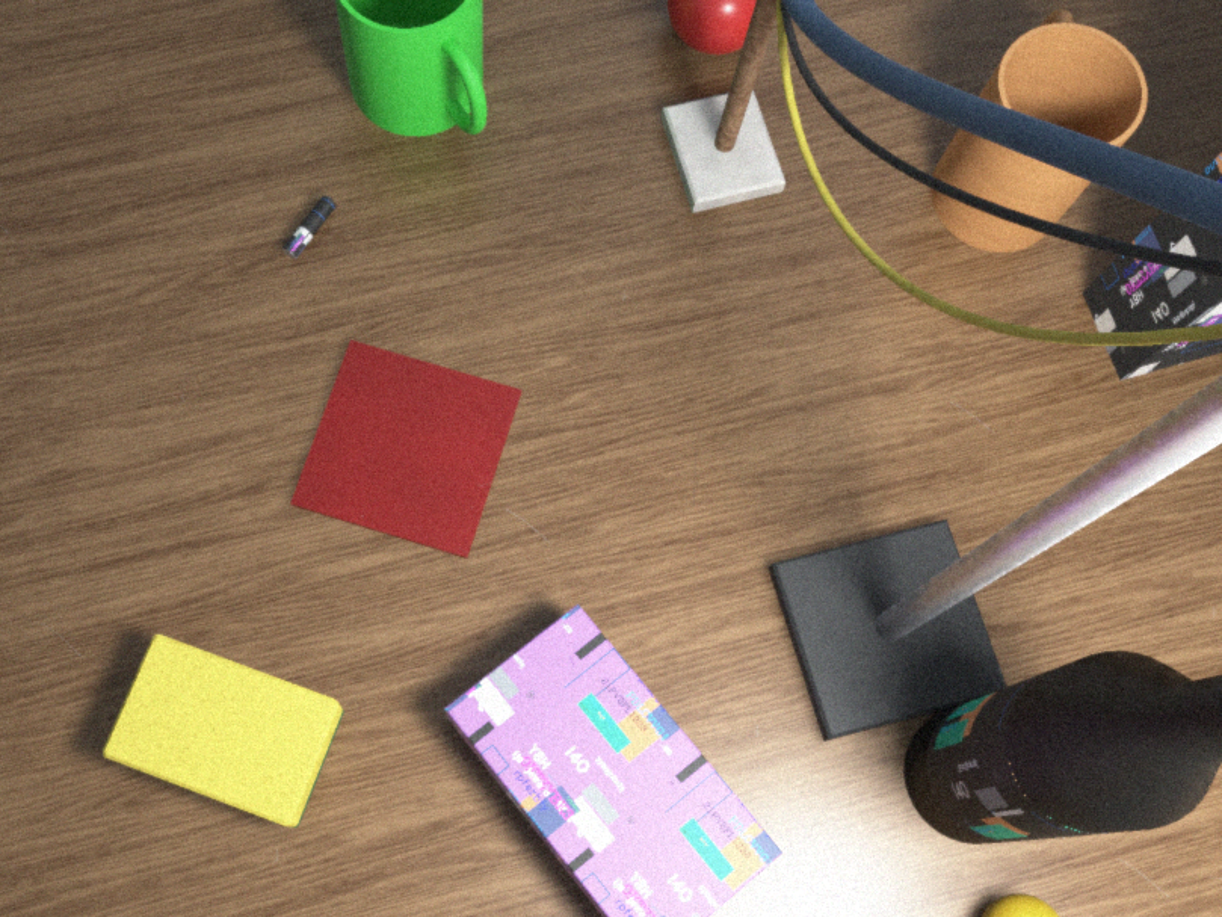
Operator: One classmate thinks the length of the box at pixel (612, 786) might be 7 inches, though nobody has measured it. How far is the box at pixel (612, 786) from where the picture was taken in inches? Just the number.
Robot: 27
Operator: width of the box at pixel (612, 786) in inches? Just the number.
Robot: 3.7
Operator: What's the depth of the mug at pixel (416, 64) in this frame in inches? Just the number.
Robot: 29.9
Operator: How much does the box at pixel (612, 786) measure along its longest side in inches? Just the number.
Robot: 6.7
